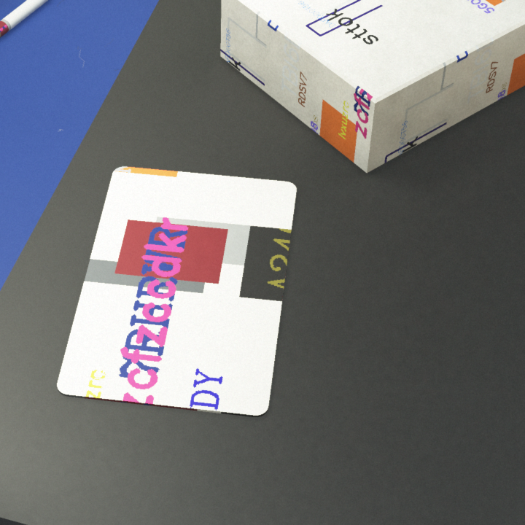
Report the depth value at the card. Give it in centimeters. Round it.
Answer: Close to 38 centimetres.
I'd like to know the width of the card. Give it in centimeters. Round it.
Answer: 5 centimetres, roughly.
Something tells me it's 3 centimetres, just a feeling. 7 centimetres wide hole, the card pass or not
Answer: Yes.
